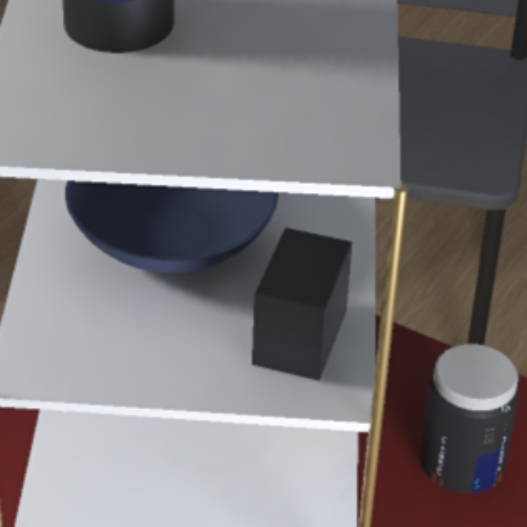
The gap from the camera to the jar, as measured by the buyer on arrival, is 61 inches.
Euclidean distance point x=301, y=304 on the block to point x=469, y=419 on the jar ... 19 inches
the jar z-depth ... 61 inches
